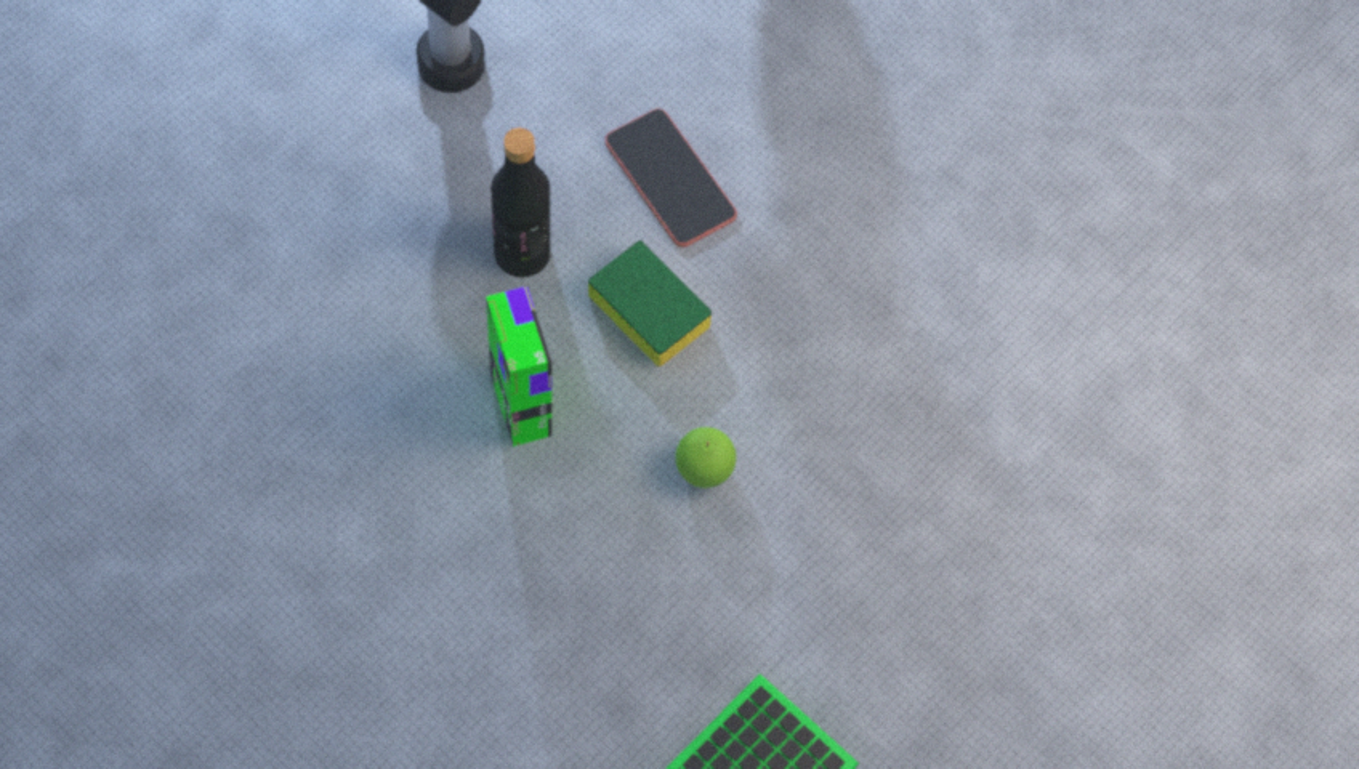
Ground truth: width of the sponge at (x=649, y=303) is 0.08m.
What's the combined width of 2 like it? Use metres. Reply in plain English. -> That would be 0.16 m.
